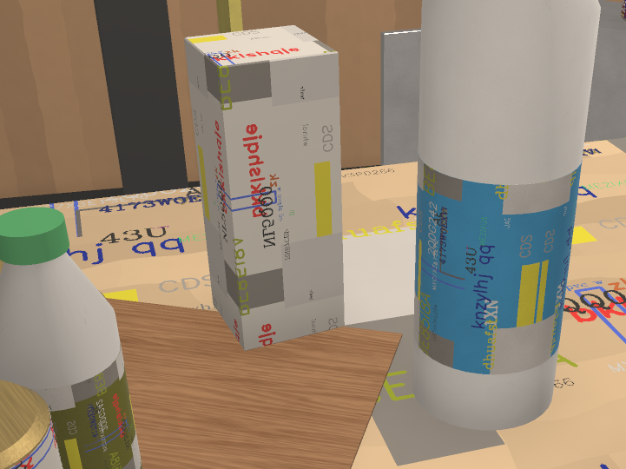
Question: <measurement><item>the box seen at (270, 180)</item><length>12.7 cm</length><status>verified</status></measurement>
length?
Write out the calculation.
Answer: True span = 12.7 cm (given)
So the length is 12.7 cm.
